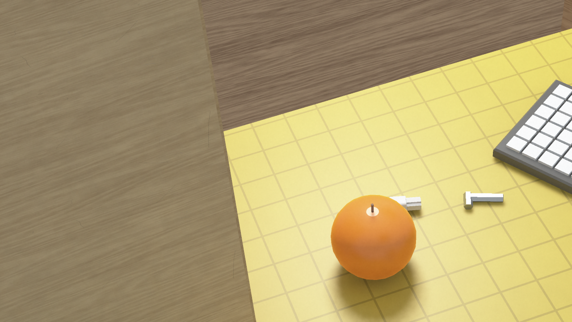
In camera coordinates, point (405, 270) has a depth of 109.9 centimeters.
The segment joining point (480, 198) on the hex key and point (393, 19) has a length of 159.2 centimeters.
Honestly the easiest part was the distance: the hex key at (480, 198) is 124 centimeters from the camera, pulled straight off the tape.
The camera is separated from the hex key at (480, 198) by 124 centimeters.
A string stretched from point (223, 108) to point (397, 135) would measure 144.1 centimeters.
